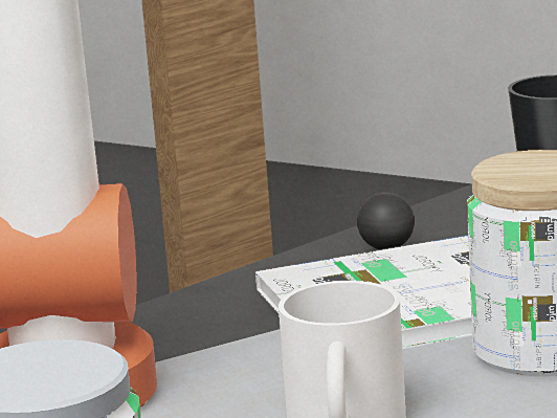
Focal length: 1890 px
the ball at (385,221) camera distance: 137.3 centimetres
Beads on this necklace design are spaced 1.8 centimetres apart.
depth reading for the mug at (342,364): 103.9 centimetres
